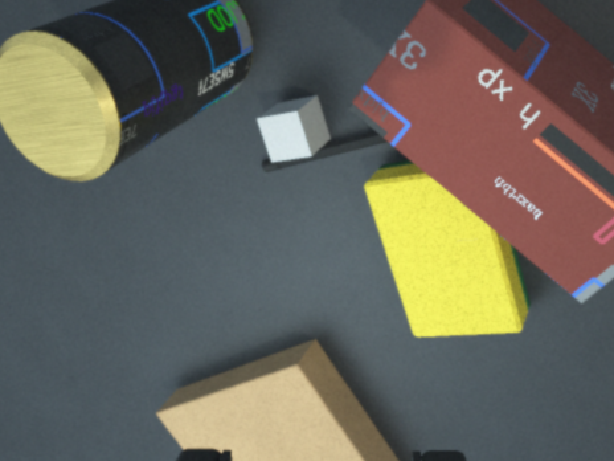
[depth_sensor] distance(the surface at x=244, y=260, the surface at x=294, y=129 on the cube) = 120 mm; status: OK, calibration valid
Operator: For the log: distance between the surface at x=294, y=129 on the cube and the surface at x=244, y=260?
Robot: 120 mm, as you mentioned.
